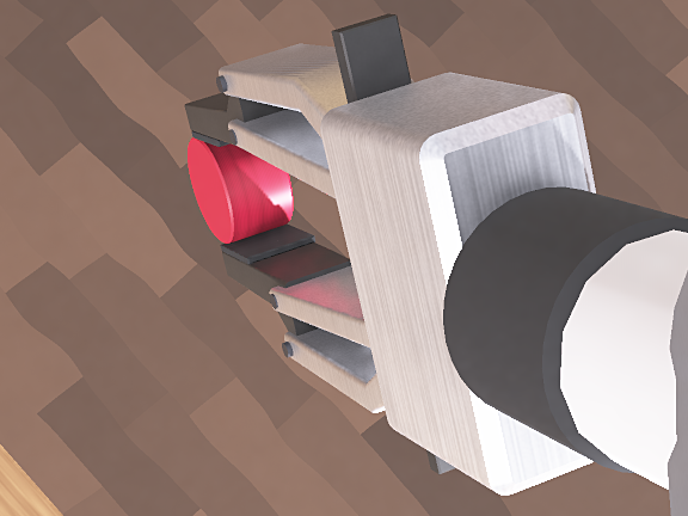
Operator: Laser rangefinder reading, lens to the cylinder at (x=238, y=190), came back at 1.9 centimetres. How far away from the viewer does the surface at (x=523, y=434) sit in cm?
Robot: 40.2 centimetres
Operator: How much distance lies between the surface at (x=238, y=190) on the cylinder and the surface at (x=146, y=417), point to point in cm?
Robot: 116.6 centimetres
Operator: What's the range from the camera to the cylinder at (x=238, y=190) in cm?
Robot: 1.9 centimetres can't be right. It looks like about 55.2 centimetres.
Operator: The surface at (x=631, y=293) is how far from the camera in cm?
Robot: 33.2 centimetres
